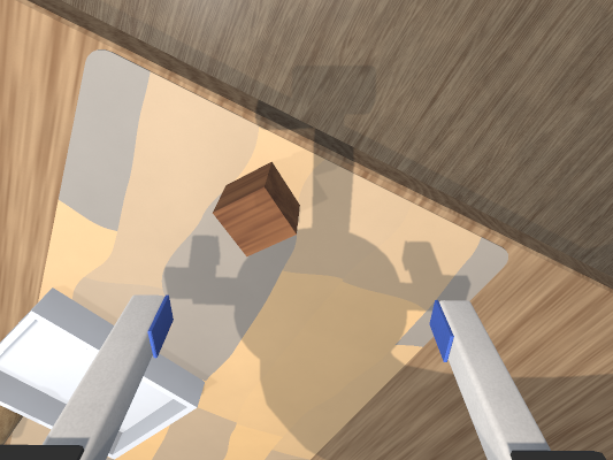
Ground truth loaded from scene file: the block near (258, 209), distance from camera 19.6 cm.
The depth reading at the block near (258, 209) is 19.6 cm.
